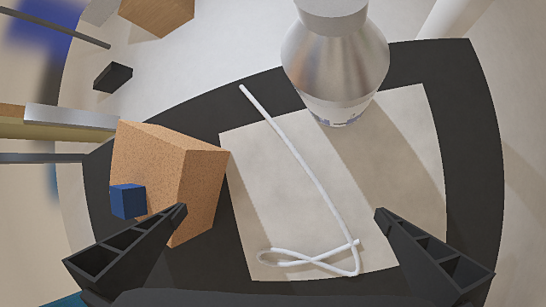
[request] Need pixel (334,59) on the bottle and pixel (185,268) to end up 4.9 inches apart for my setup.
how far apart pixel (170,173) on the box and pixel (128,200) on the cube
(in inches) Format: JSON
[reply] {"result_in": 2.3}
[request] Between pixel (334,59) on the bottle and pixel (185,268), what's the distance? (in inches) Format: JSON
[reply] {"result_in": 13.7}
